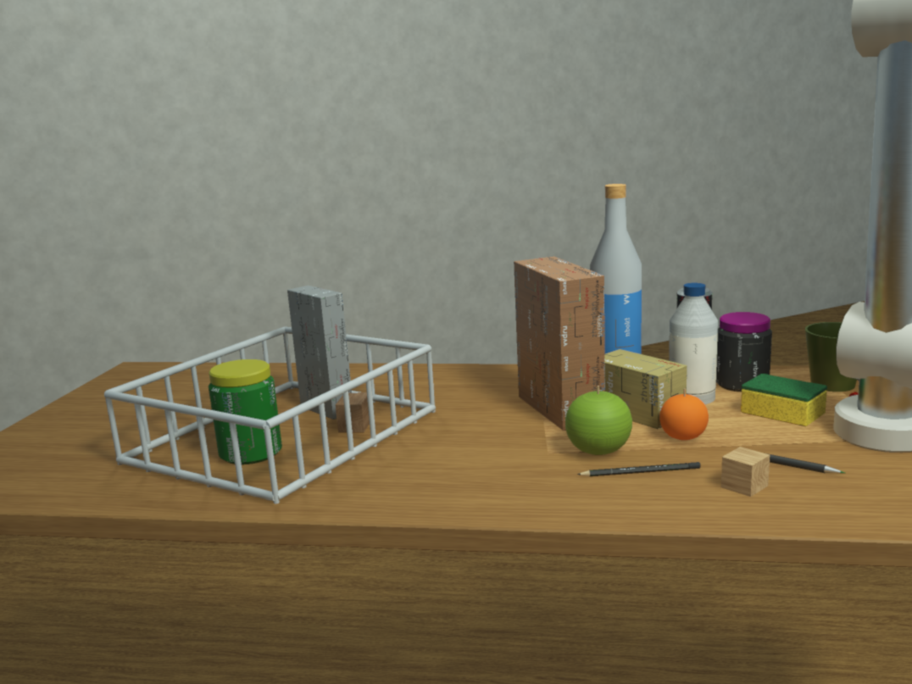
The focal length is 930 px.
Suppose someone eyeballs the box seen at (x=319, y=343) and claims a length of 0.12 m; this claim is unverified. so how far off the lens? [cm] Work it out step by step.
Real size: about 14.9 cm
Edge pixels: (313, 286), (326, 391)
Apparent size = sqrt((326 - 313)^2 + (391 - 286)^2) = 106 px
Depth = focal length * real size / apparent size = 930 * 14.9 / 106 = 130.7 cm
